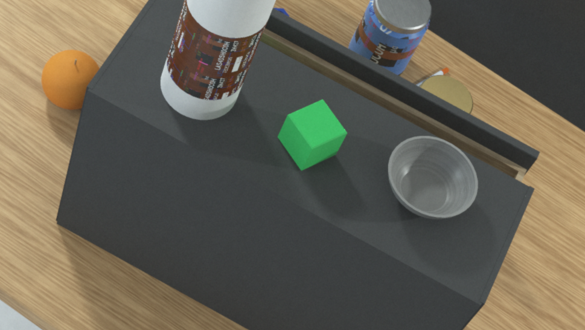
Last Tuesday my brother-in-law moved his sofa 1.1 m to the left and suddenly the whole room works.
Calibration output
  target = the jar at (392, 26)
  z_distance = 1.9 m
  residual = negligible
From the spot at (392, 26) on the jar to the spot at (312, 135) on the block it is 0.4 m.
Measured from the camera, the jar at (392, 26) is 1.9 m away.
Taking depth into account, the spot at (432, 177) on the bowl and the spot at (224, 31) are 0.3 m apart.
